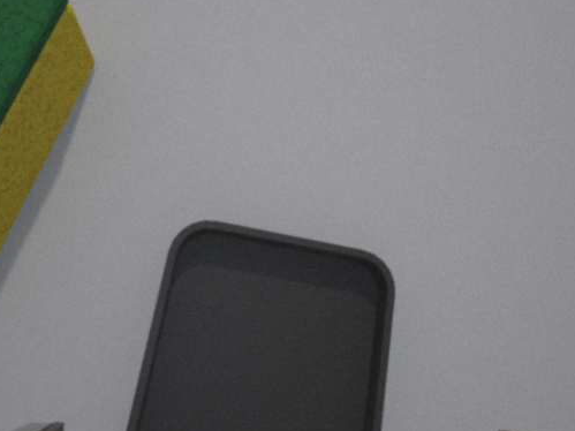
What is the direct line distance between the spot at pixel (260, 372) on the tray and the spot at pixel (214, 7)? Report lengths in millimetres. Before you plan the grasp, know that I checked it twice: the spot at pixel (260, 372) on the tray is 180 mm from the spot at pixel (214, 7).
180

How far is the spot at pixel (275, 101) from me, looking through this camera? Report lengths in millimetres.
231

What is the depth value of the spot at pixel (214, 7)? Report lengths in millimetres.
239

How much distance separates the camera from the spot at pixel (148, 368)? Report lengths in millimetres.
176

